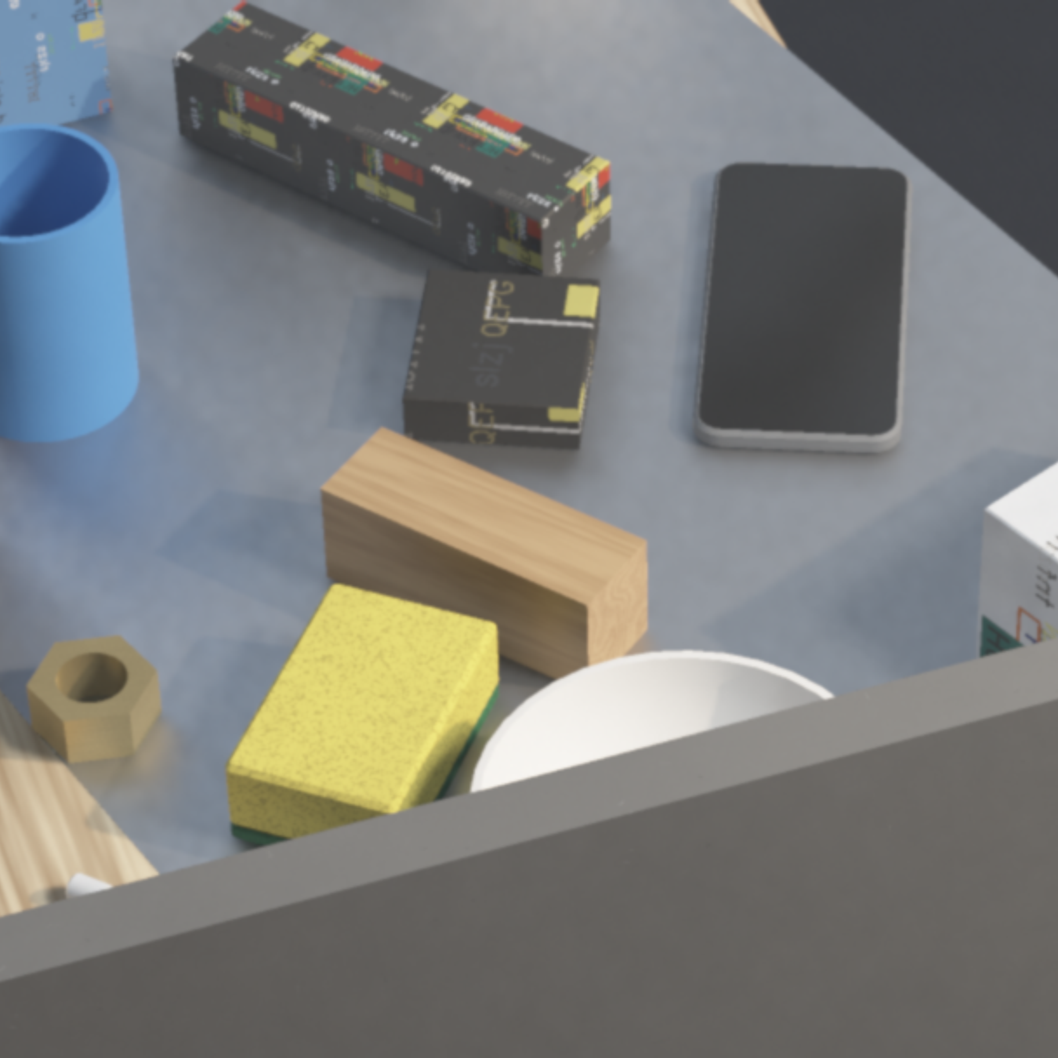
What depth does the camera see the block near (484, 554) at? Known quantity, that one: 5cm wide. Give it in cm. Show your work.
Real span = 5.0 cm, as given
Edges: (460, 613), (515, 485)
Span in pixels = √((515 - 460)² + (613 - 485)²) = 139 px
Focal length ≈ 4940 px
Depth = focal length × real span / span in pixels = 4940 × 5.0 / 139 = 177.7 cm
